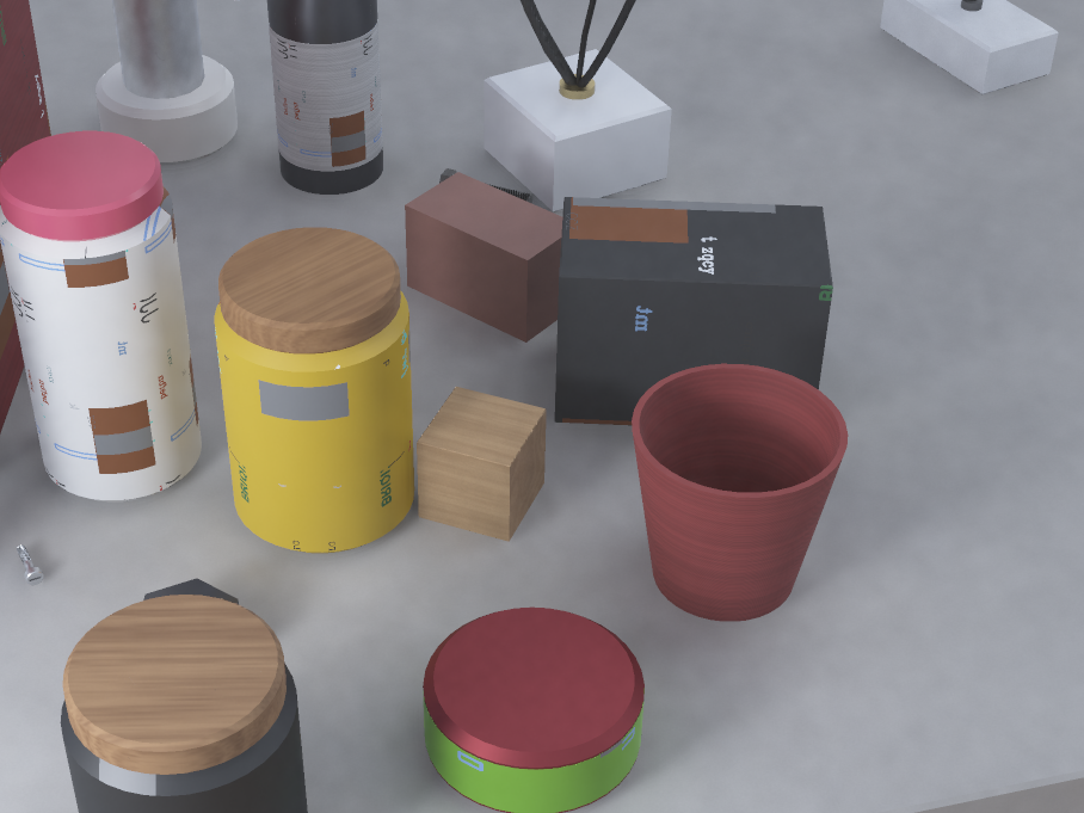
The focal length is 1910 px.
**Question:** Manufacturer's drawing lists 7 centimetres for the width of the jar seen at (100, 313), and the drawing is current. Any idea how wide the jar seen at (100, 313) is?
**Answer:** That's given as 7 centimetres.

